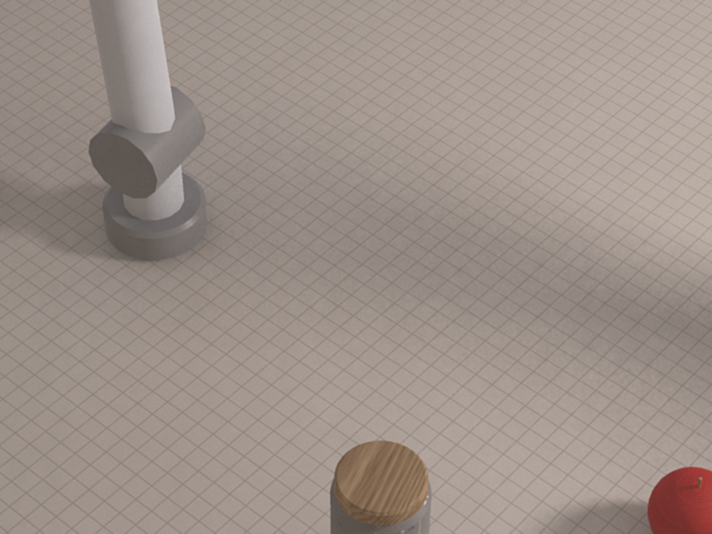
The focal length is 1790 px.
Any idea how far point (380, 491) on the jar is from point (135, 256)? 44 centimeters
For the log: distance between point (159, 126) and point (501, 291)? 33 centimeters
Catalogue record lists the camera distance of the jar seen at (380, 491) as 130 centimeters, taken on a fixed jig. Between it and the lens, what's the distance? 130 centimeters
